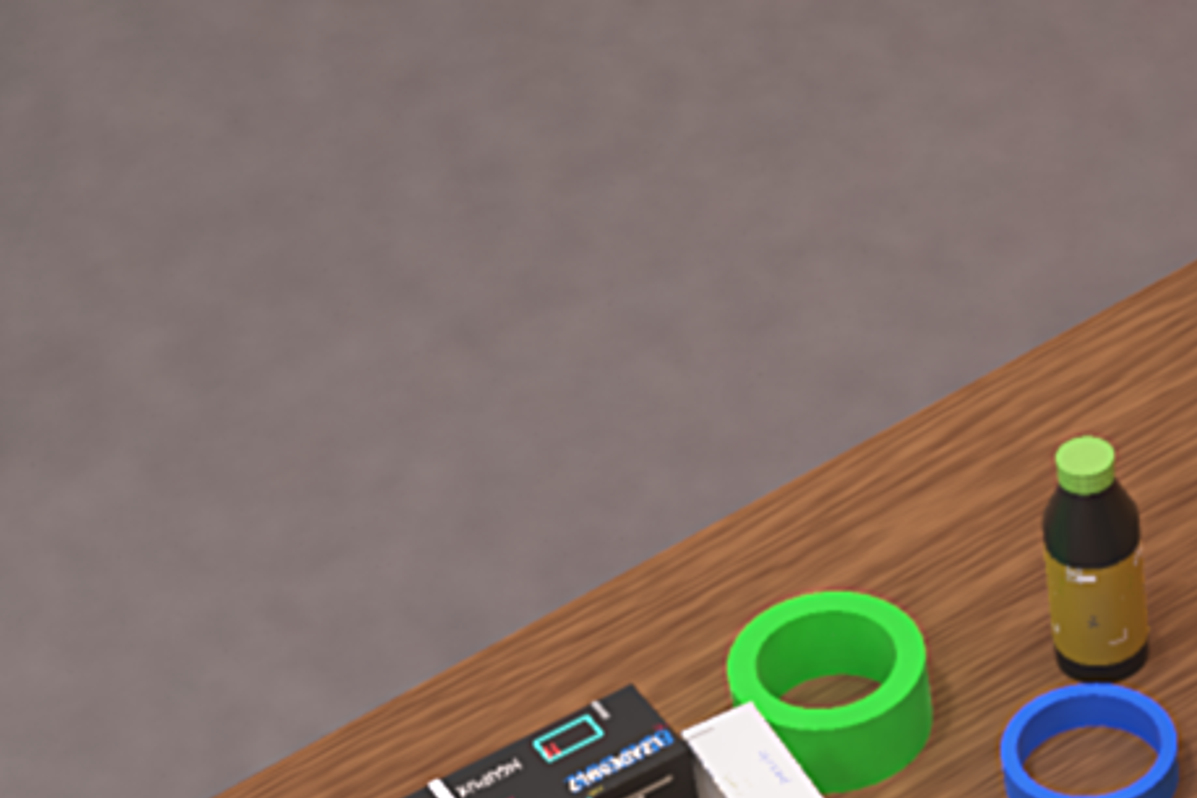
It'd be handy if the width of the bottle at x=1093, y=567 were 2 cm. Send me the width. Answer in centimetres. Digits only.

5

